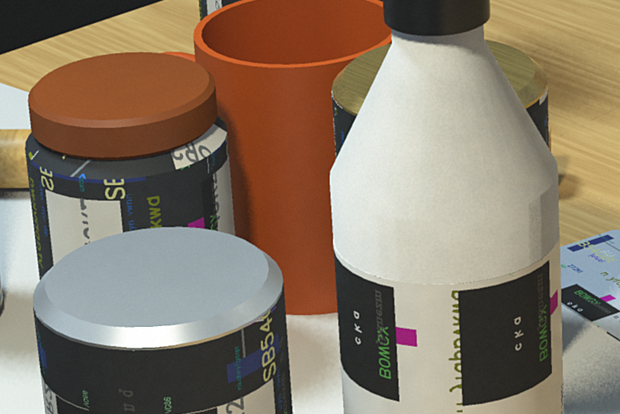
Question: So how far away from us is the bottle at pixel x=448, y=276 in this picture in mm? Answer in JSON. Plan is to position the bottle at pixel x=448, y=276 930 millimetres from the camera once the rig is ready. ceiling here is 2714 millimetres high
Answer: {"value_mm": 744}

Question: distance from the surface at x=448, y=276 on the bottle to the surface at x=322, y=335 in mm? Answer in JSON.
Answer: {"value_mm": 237}

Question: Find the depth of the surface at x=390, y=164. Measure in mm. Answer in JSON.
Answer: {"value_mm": 742}

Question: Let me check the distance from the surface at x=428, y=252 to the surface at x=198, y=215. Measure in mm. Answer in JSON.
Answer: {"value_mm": 197}

